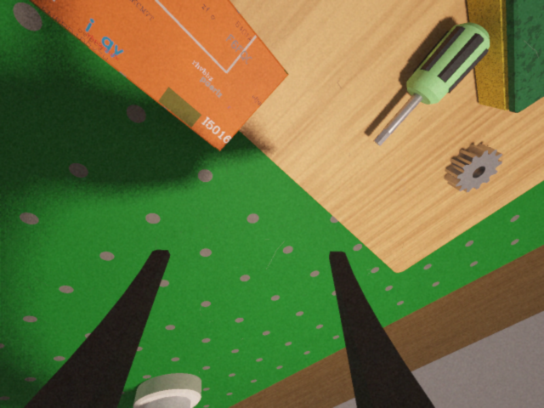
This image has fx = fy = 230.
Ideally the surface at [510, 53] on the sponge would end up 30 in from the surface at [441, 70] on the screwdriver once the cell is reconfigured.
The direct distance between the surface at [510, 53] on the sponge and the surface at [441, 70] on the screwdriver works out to 1.5 in.
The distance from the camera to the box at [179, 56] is 4 in.
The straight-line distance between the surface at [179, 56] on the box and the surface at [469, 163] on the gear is 8.9 in.
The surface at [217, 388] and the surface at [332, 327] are 8.8 in apart.
